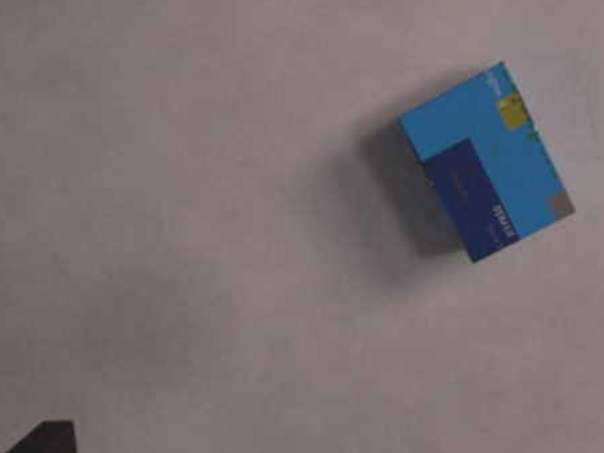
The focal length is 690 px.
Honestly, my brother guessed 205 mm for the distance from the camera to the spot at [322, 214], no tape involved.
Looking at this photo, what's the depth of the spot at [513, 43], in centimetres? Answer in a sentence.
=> Relative to the camera, the spot at [513, 43] sits at a depth of 26.5 cm.
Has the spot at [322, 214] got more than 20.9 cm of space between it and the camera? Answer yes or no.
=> Yes.
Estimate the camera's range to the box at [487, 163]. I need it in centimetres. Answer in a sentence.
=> The distance between the lens and the box at [487, 163] is 24.7 cm.
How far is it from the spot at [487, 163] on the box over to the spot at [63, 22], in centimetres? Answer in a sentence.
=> Between the spot at [487, 163] on the box and the spot at [63, 22], the distance is 17.5 cm.
